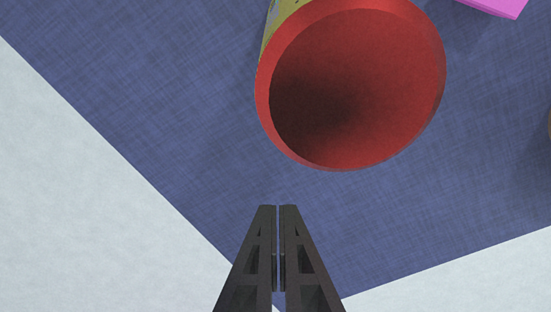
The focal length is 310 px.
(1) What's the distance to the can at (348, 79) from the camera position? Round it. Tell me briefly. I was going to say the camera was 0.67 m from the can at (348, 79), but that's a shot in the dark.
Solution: 0.08 m.
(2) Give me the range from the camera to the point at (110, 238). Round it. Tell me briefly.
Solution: Depth: 1.38 m.
